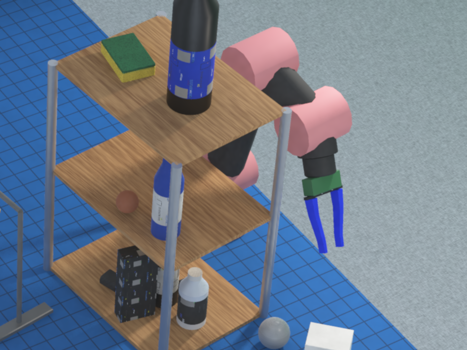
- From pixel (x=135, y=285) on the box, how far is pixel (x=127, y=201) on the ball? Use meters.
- Straight line: 0.21 m.
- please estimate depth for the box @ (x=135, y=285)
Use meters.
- Estimated at 4.57 m.
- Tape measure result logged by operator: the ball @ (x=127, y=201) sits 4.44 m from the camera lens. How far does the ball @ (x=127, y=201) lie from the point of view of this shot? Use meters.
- It's 4.44 m.
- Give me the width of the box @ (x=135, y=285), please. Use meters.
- 0.09 m
